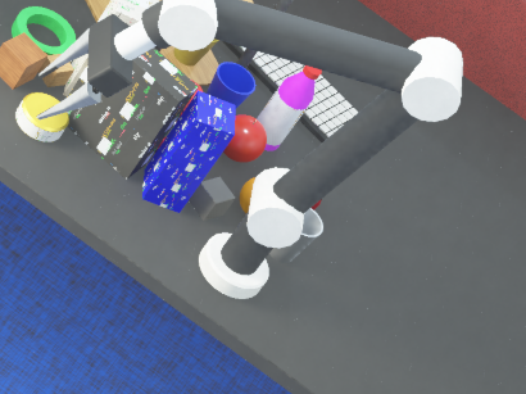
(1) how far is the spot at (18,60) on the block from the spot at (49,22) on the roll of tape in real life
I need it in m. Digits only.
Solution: 0.19
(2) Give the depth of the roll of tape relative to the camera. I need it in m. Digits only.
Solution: 4.19
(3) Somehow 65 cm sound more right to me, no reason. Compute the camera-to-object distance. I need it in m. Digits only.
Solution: 4.19
